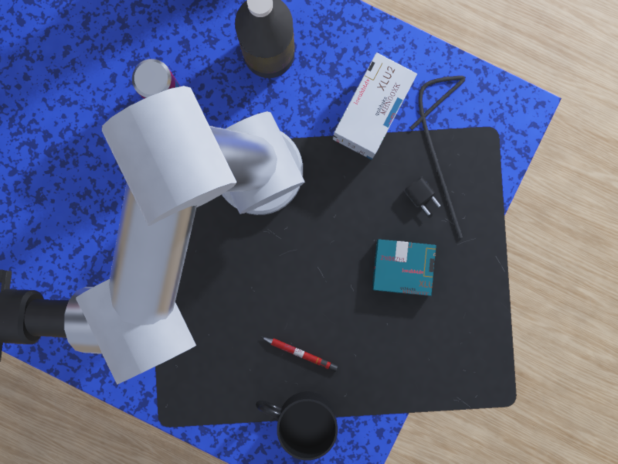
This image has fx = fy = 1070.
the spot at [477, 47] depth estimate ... 237.8 cm
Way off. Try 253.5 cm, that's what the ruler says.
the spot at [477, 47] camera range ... 253.5 cm
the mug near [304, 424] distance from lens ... 165.5 cm
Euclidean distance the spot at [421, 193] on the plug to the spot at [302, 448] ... 43.1 cm
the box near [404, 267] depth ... 163.8 cm
